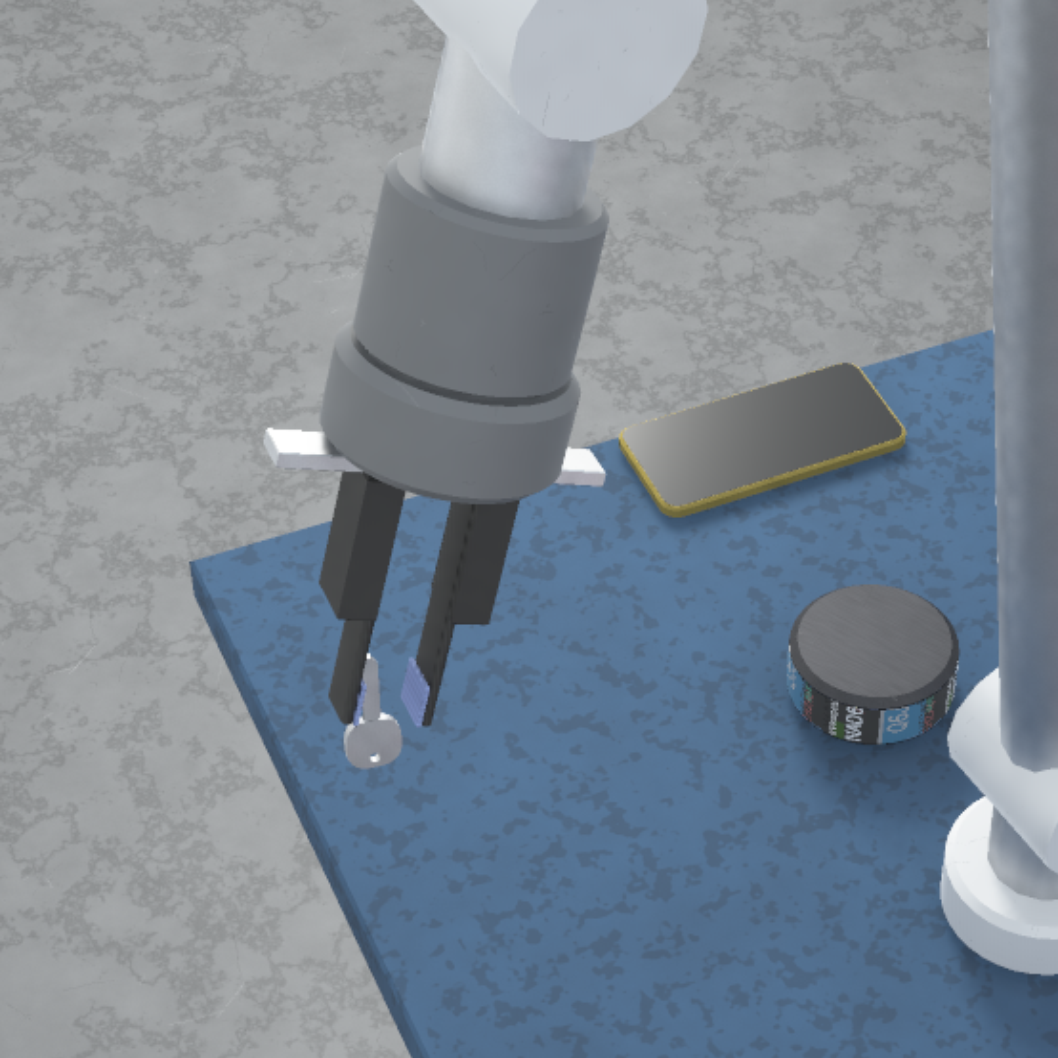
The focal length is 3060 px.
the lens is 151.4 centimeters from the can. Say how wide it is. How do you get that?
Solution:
Depth = 151.4 cm (from the question)
Edge pixels: (787, 664), (957, 664)
Apparent span = 957 - 787 = 170 px
Real span = depth * apparent span / focal length = 151.4 * 170 / 3060 = 8.4 cm
